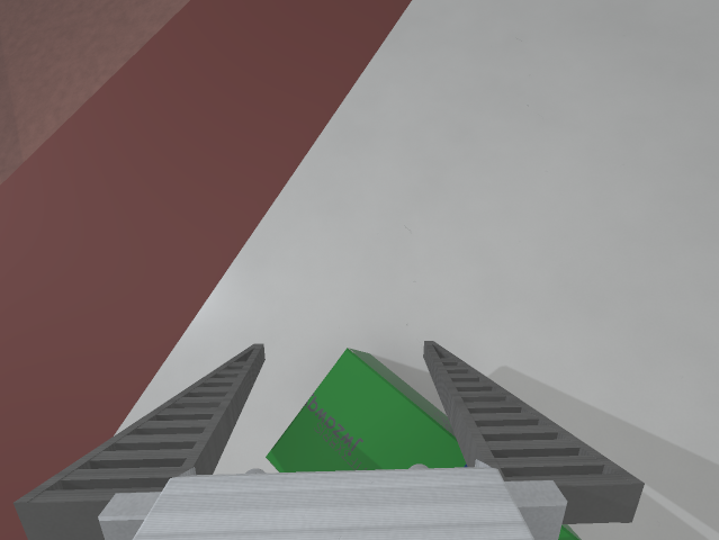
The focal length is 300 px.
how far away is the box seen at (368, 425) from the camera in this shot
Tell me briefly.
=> About 113 millimeters from the camera.
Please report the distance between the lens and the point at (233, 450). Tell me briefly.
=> Somewhere near 175 millimeters.
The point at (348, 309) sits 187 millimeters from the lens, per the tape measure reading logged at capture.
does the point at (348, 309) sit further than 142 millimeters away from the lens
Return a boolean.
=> True
